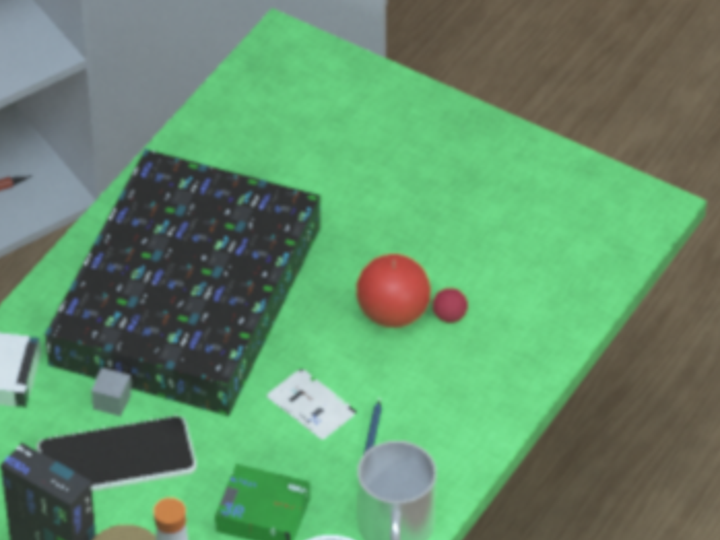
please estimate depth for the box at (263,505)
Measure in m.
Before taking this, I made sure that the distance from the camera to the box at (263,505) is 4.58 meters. 4.58 meters.
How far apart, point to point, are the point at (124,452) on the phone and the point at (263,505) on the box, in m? 0.23 meters.
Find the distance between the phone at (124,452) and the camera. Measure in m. 4.68 meters.
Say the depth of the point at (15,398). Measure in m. 4.73 meters.
